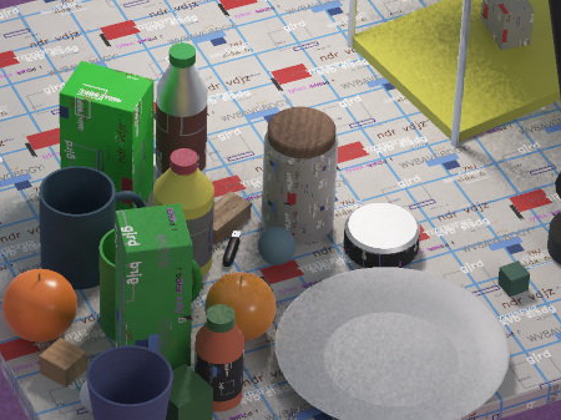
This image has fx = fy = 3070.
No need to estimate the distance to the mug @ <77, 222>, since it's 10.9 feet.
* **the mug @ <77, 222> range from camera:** 10.9 feet
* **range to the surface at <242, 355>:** 10.6 feet
